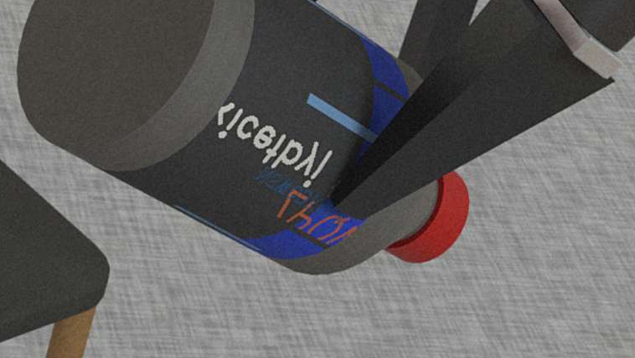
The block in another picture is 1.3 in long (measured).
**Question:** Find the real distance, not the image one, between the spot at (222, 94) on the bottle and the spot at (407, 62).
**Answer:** 84.7 in

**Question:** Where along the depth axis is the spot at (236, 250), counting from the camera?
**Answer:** 101.7 in

